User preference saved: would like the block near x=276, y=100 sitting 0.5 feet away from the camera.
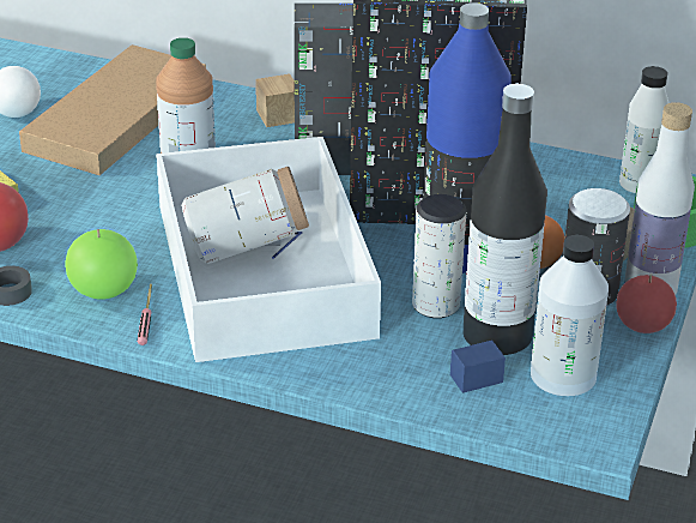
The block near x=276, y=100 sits 6.8 feet from the camera.
